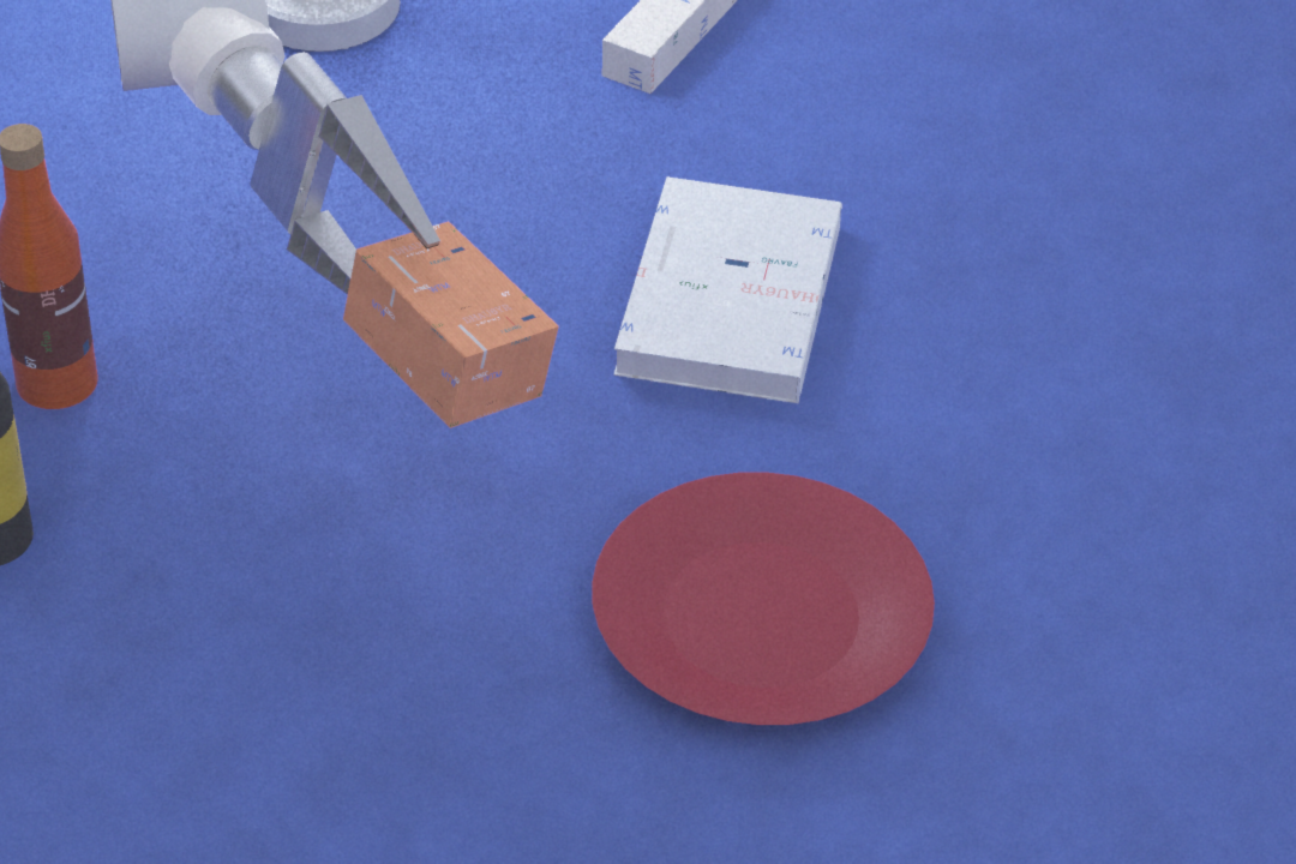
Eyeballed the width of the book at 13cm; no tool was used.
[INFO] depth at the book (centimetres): 229
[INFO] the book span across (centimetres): 14
